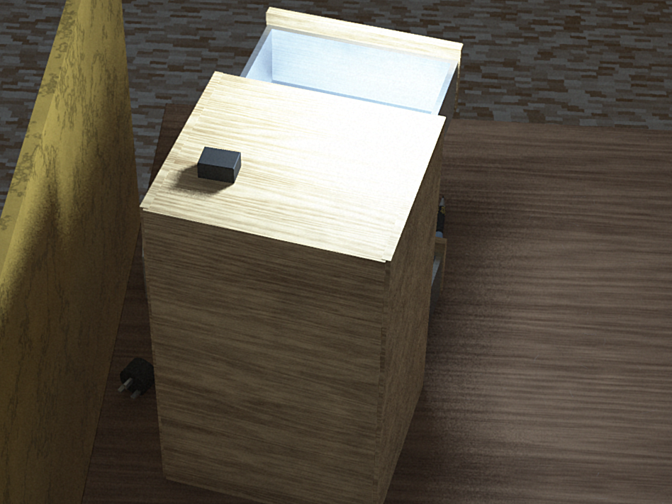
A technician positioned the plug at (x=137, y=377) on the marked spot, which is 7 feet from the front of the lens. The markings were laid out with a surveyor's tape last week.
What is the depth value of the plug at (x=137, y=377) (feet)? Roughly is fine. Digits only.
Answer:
7
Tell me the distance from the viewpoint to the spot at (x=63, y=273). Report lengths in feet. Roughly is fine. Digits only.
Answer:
7
